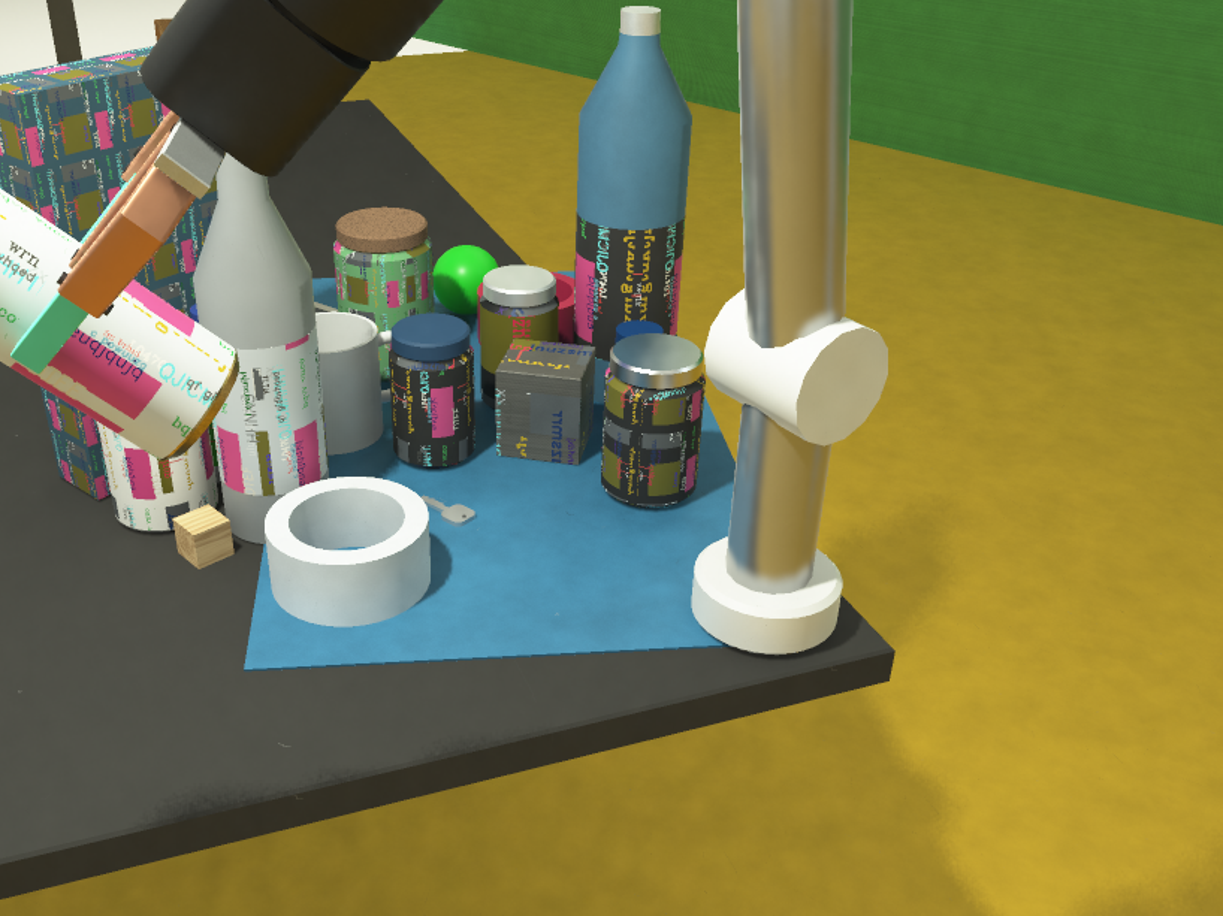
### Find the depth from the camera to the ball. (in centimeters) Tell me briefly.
The camera is separated from the ball by 118.4 cm.

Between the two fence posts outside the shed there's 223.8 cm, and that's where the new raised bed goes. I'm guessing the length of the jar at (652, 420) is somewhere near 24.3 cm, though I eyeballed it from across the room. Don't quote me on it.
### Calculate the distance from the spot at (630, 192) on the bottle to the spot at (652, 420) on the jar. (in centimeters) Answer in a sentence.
The direct distance between the spot at (630, 192) on the bottle and the spot at (652, 420) on the jar works out to 20.1 cm.

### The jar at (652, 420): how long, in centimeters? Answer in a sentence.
The span of the jar at (652, 420) along its longest direction is 12.5 cm.

